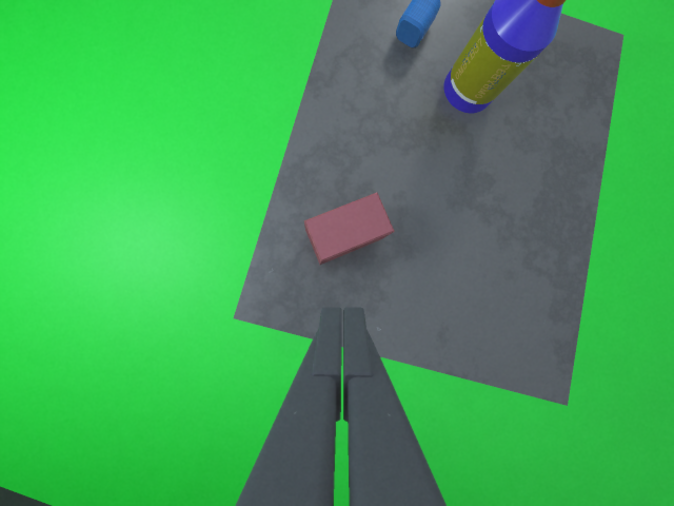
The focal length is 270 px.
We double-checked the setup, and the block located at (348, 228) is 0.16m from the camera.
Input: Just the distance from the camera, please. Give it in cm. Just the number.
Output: 16
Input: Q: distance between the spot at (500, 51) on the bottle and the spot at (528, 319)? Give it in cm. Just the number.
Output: 18
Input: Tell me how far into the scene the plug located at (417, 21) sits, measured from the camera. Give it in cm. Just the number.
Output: 19.3
